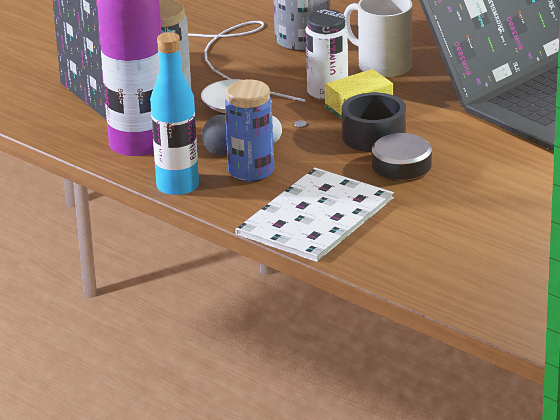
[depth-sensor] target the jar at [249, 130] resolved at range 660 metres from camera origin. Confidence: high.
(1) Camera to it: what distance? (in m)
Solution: It looks closer to 2.89 metres, so I'd double-check that 660 metres.
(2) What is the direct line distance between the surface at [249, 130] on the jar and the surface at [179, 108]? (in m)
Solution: 0.11 metres.
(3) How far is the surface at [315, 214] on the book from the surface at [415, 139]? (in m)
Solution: 0.22 metres.
